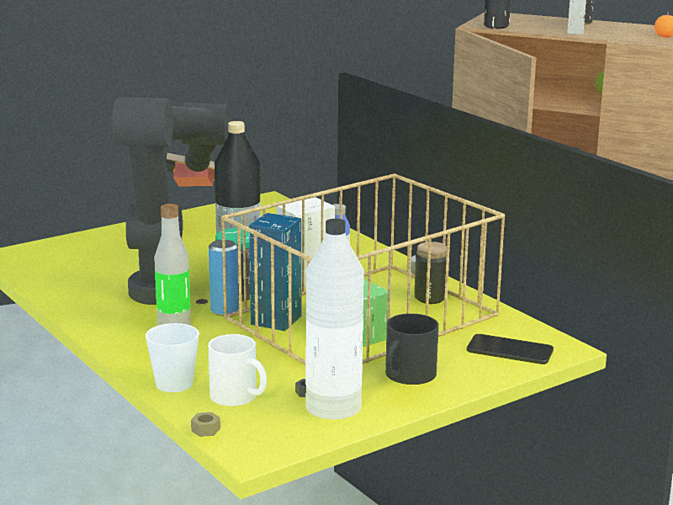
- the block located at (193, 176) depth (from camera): 2.73m
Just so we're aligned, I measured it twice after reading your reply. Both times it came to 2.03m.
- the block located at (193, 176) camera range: 2.03m
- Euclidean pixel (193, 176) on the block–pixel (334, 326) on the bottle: 0.71m
